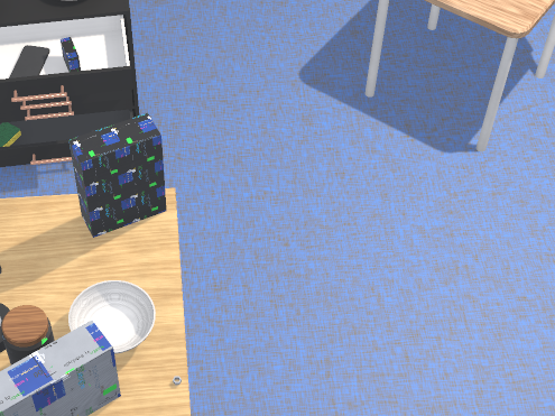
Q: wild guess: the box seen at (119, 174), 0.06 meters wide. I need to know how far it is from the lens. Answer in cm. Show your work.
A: Actual span ≈ 15.9 cm
Edges: (77, 189), (162, 160)
Apparent span = √((162 − 77)² + (189 − 160)²) = 90 px
Focal length ≈ 1040 px
Distance = focal length × actual span / apparent span = 1040 × 15.9 / 90 = 183.7 cm
